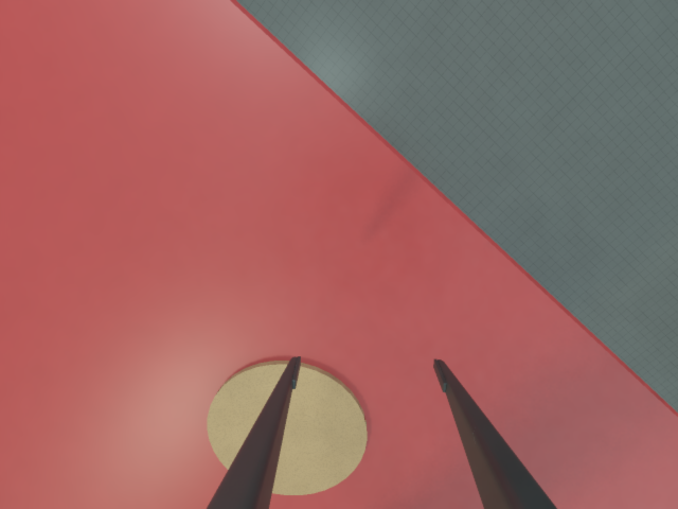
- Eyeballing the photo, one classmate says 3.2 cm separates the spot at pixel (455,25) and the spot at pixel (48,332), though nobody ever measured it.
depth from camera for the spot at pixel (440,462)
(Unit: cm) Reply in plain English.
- Close to 25.2 cm.
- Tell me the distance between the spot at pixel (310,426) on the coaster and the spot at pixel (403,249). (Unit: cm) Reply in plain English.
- My estimate is 12.8 cm.
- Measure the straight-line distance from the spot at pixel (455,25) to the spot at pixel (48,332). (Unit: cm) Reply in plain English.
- I get 84.4 cm.
